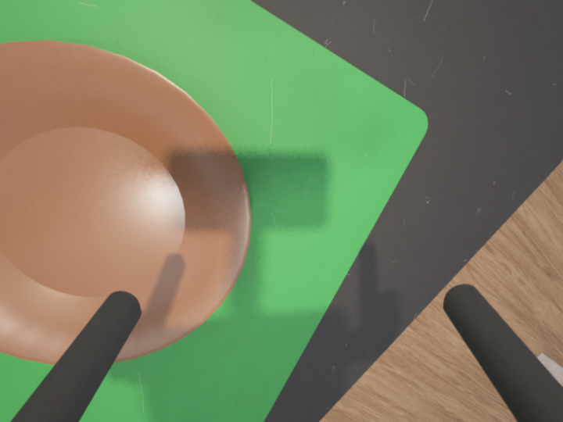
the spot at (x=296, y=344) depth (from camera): 28 centimetres
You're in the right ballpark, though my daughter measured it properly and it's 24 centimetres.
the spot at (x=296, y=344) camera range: 24 centimetres
